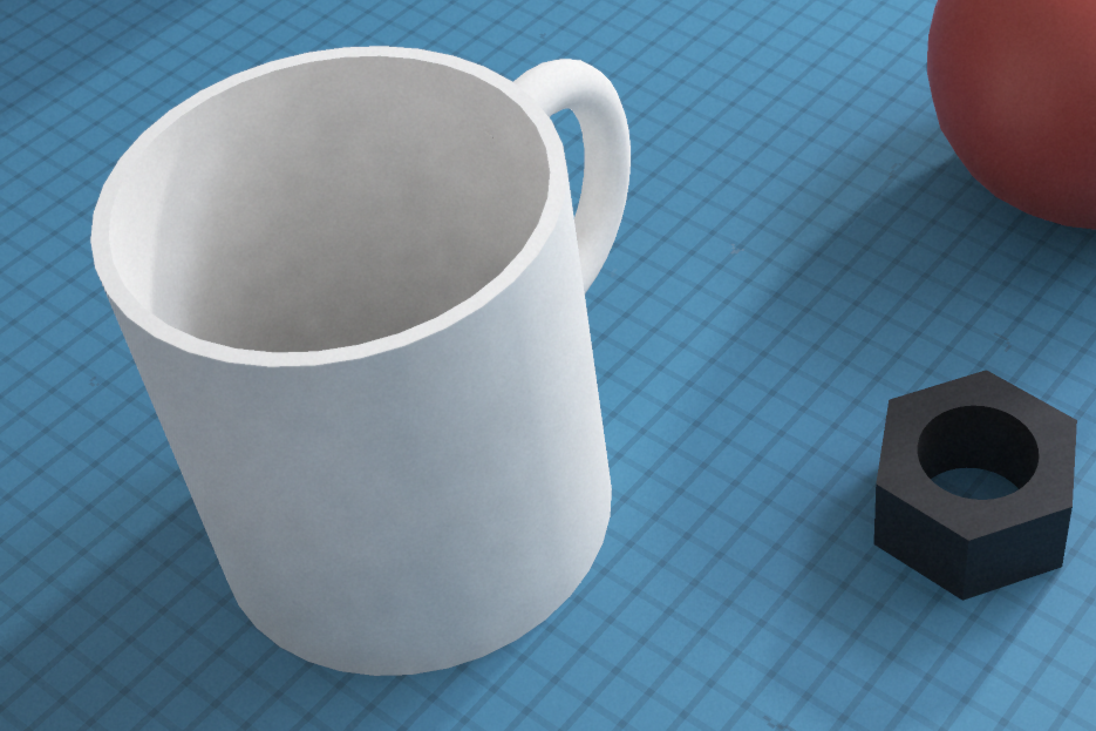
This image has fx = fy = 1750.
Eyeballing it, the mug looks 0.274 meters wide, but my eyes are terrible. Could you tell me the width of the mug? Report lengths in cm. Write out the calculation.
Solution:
Depth ~ 31.1 cm
Edge pixels: (129, 346), (595, 373)
Apparent size = sqrt((595 - 129)**2 + (373 - 346)**2) = 467 px
Physical size = depth * apparent size / focal length = 31.1 * 467 / 1750 = 8.3 cm
